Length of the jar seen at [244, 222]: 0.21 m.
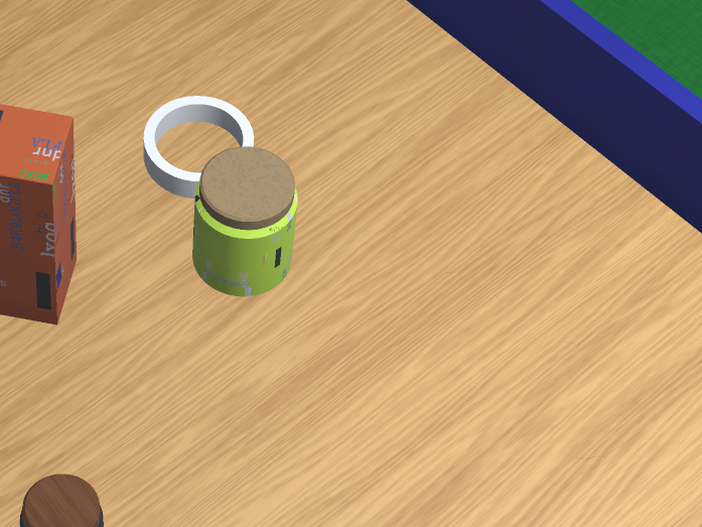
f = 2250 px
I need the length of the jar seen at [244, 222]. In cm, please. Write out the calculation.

Actual size = 21.0 cm (from the question)
No estimate is needed, so the answer is 21.0 cm.
